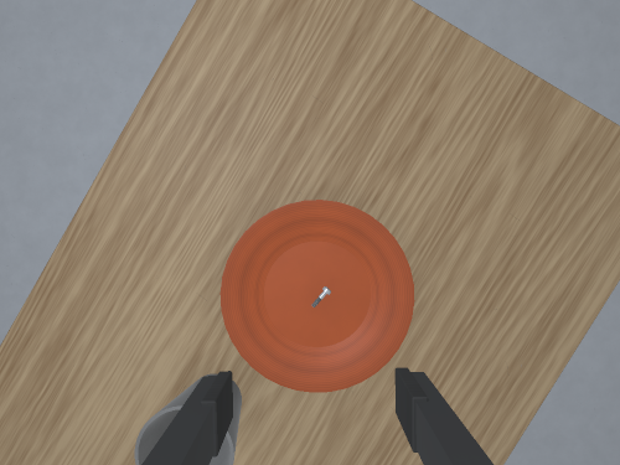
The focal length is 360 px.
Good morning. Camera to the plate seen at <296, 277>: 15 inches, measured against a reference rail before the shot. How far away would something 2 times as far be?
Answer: 30 inches
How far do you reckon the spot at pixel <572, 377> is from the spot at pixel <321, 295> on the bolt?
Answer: About 48.2 inches
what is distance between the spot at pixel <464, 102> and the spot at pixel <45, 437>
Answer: About 22.9 inches
